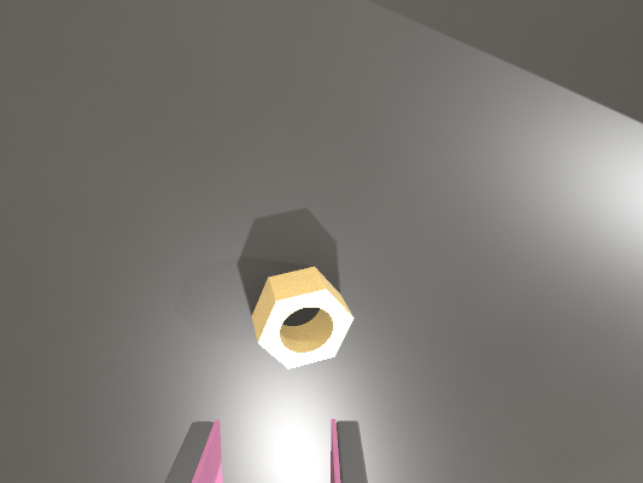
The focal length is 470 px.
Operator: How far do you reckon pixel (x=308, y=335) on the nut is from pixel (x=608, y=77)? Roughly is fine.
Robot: roughly 18 centimetres
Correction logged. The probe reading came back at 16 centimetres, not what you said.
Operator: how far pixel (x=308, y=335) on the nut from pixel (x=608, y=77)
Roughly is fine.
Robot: 16 centimetres
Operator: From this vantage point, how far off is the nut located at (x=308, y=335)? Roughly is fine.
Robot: roughly 19 centimetres
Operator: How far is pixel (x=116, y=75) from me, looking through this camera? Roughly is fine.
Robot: roughly 14 centimetres
